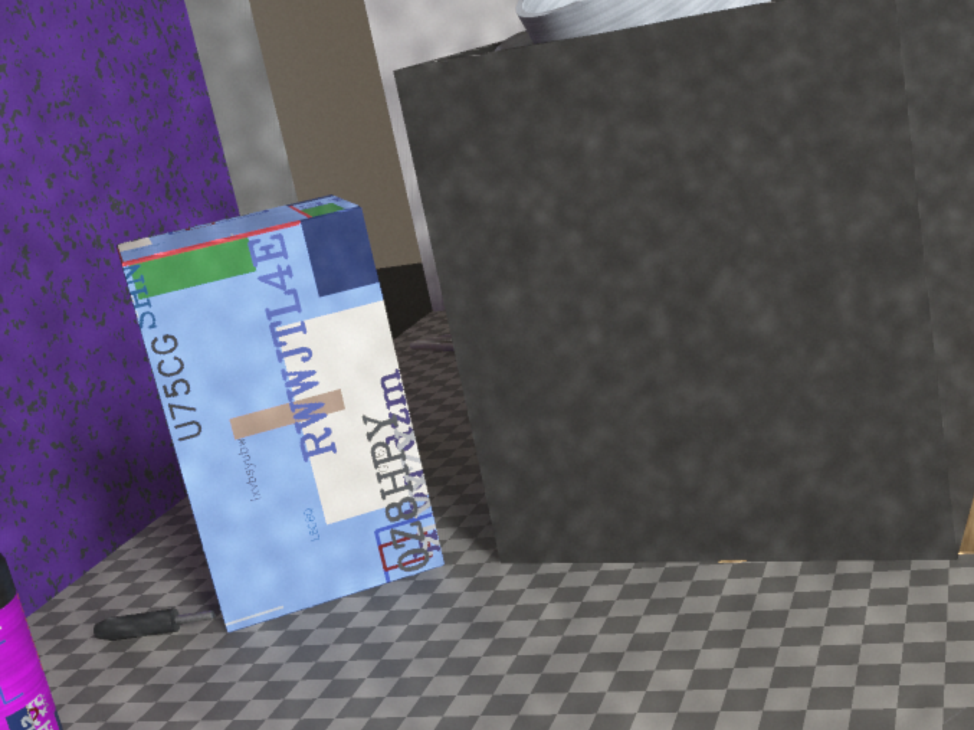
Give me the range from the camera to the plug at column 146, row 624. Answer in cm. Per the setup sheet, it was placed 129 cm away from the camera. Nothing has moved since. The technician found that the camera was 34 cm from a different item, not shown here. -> 129
